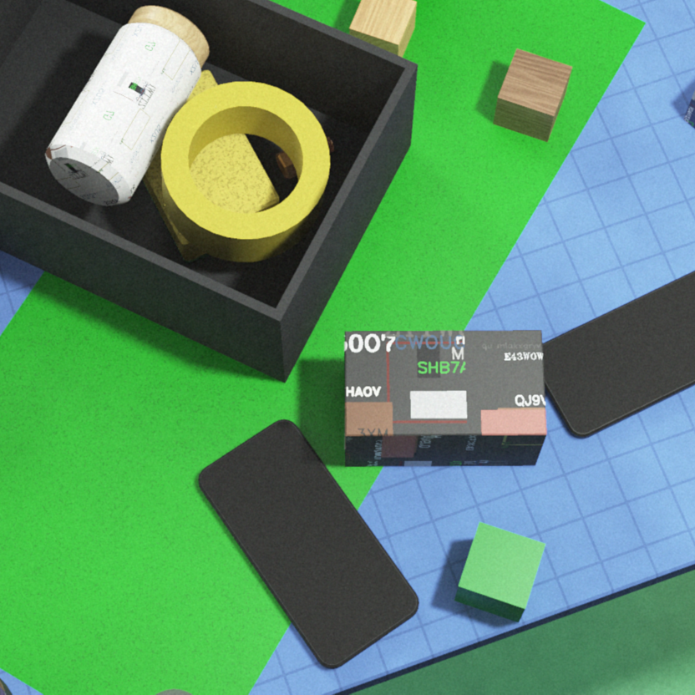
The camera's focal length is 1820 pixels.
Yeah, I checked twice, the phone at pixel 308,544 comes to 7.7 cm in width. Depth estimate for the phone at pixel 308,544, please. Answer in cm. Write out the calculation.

True size ≈ 7.7 cm (as stated)
Opposite edges: (260, 575), (356, 509)
Size in pixels = √((356 - 260)² + (575 - 509)²) = 116 px
Depth = focal length × true size / size in pixels = 1820 × 7.7 / 116 = 120.8 cm
